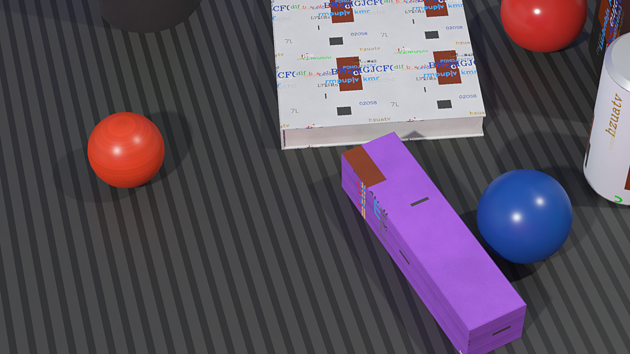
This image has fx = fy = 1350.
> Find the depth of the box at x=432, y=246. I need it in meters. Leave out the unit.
0.926
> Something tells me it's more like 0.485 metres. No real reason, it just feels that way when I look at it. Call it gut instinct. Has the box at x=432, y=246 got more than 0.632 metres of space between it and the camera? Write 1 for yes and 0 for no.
1
